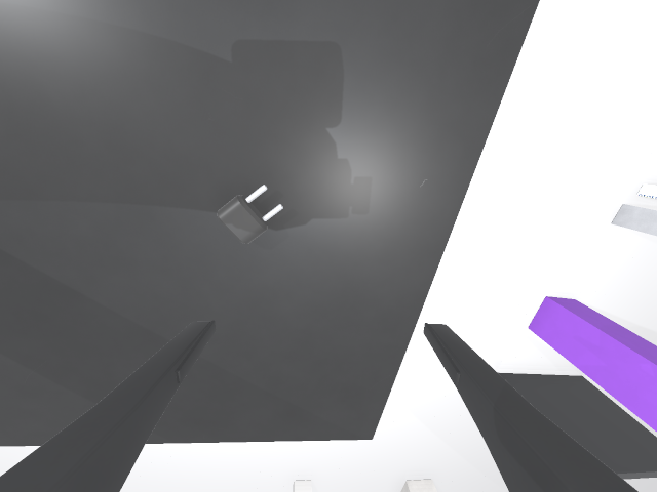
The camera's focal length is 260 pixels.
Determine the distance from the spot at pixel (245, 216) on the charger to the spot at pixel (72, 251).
14.5 centimeters
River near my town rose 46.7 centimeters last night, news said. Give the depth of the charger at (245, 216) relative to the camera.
19.6 centimeters
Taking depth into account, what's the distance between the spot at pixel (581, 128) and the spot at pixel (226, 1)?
128.1 centimeters
